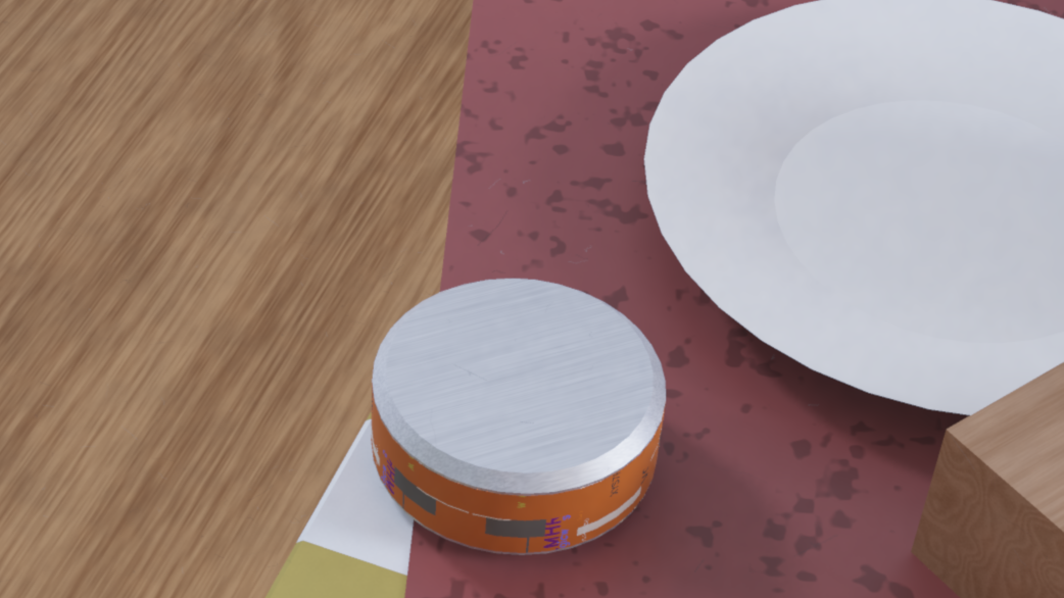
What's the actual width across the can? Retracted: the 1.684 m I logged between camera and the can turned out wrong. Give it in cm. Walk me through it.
Distance ≈ 63.2 cm
Edge pixels: (372, 413), (662, 420)
Apparent size = sqrt((662 - 372)^2 + (420 - 413)^2) = 290 px
Focal length ≈ 2220 px
Real size = distance * apparent size / focal length = 63.2 * 290 / 2220 = 8.3 cm
